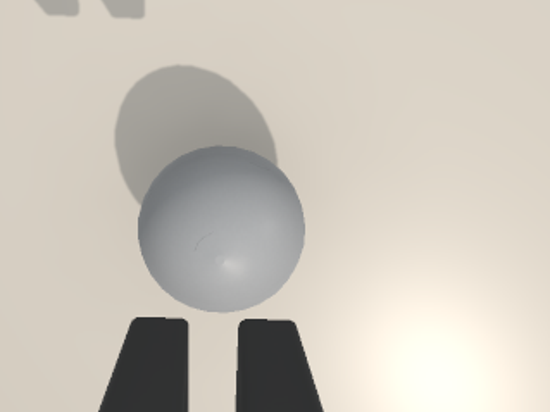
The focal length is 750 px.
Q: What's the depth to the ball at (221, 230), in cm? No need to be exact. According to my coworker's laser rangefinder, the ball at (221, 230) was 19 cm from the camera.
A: 19
